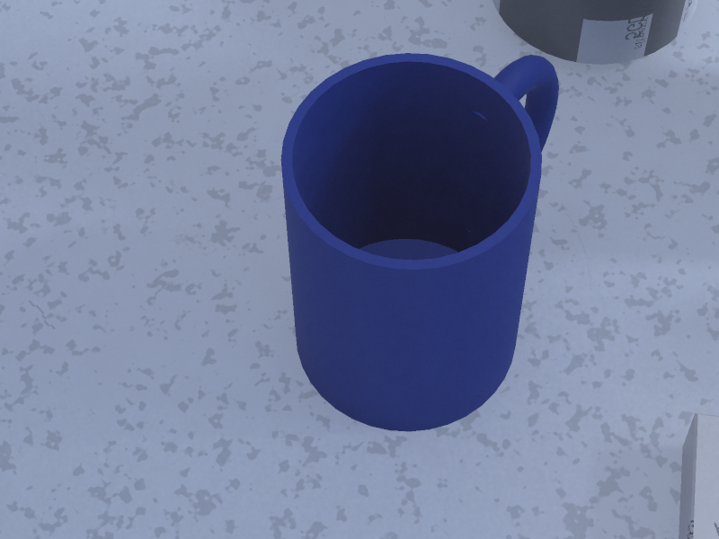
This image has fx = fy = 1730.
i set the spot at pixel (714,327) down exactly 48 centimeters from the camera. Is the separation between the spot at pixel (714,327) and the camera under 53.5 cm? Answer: Yes
